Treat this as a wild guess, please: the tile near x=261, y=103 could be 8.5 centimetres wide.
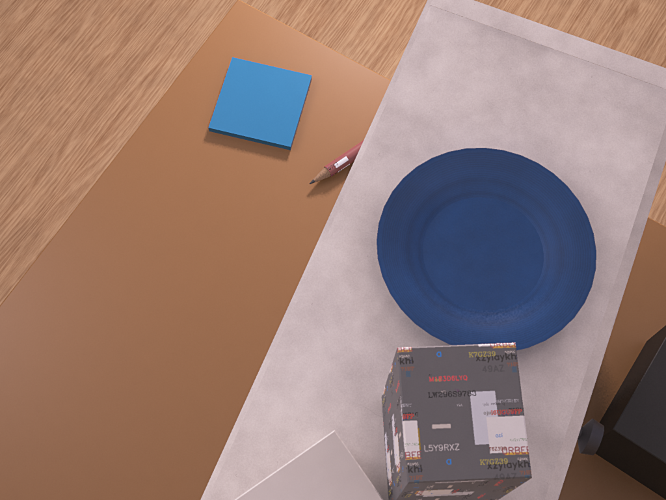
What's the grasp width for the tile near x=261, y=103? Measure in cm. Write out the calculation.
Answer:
Depth ≈ 109.6 cm
Endpoints: (219, 93), (301, 112)
Size in the image = sqrt((301 - 219)^2 + (112 - 93)^2) = 84 px
Focal length ≈ 950 px
Physical size = depth * size in the image / focal length = 109.6 * 84 / 950 = 9.7 cm
